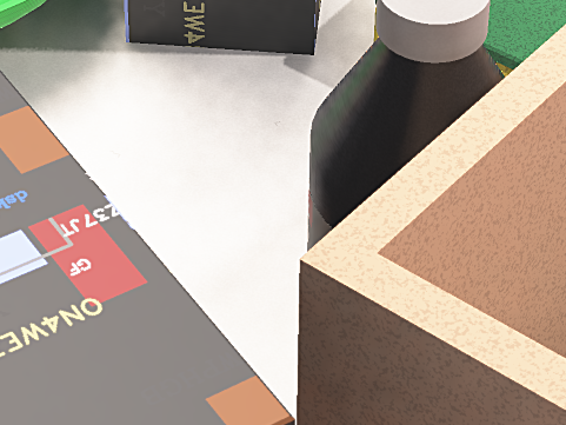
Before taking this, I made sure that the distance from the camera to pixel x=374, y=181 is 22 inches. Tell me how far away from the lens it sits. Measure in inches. 22 inches.
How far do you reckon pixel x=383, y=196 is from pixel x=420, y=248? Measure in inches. Around 0.6 inches.
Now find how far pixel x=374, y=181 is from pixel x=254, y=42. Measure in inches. Around 8.4 inches.
